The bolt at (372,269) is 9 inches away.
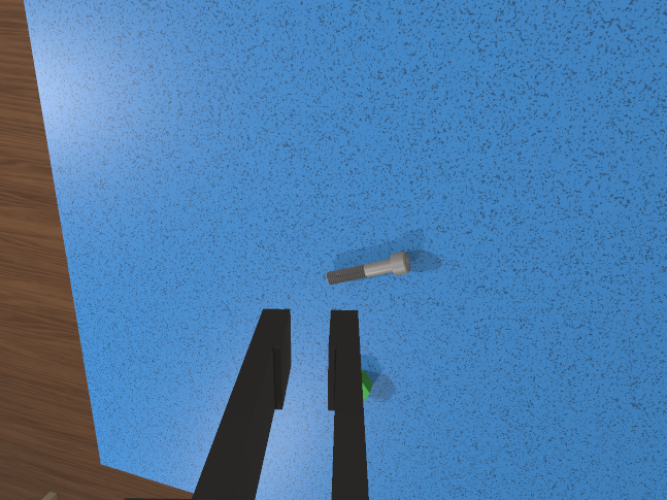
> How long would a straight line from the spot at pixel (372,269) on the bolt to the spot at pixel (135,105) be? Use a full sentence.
Measured point to point, the spot at pixel (372,269) on the bolt and the spot at pixel (135,105) are 6 inches apart.
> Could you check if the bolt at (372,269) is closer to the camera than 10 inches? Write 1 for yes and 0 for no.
1
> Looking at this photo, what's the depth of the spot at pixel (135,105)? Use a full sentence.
The spot at pixel (135,105) is at a depth of 10 inches.
